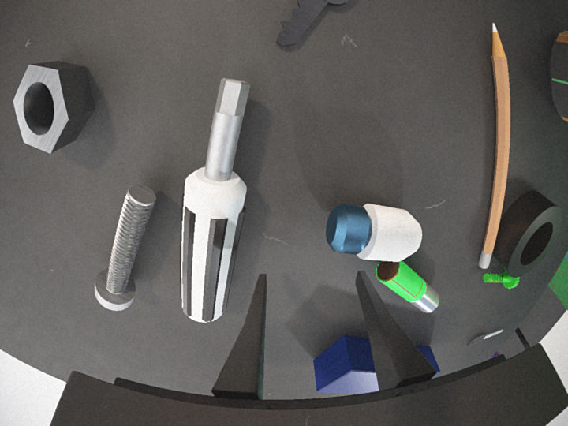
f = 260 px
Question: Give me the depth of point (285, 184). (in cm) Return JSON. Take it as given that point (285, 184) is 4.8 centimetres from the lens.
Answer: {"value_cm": 4.8}

